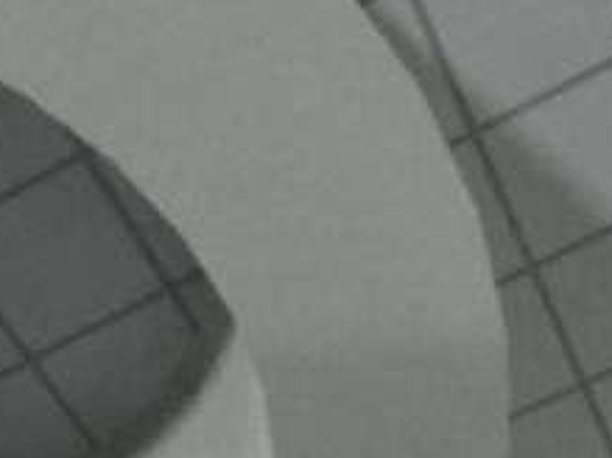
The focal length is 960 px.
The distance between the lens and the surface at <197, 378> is 112 millimetres.
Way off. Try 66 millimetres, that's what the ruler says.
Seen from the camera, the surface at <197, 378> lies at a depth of 66 millimetres.
